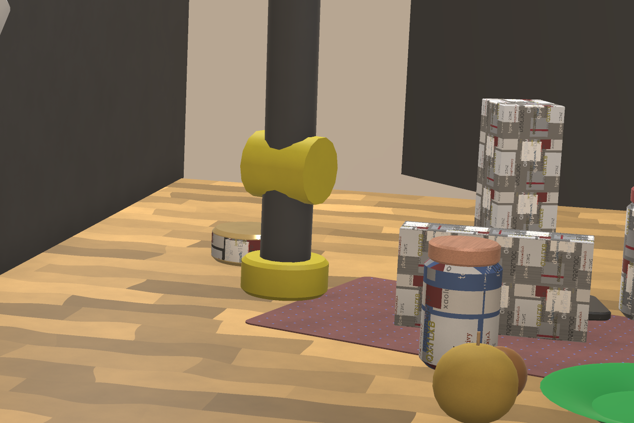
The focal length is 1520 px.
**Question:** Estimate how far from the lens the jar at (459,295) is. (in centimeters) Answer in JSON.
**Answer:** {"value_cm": 121.9}

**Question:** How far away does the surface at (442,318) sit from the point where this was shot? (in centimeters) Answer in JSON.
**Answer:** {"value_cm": 122.8}

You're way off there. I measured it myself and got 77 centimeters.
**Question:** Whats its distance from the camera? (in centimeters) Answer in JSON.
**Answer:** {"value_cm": 77}

